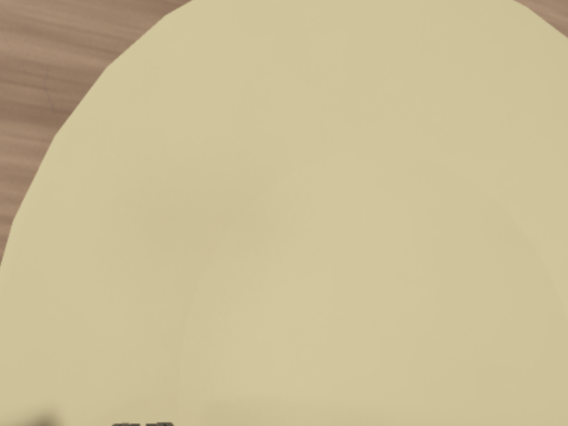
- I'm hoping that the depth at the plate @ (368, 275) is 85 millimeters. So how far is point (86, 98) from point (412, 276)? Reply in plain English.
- Between point (86, 98) and point (412, 276), the distance is 116 millimeters.
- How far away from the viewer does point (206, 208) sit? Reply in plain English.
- Seen from the camera, point (206, 208) lies at a depth of 213 millimeters.
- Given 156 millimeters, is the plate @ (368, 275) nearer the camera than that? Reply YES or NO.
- NO
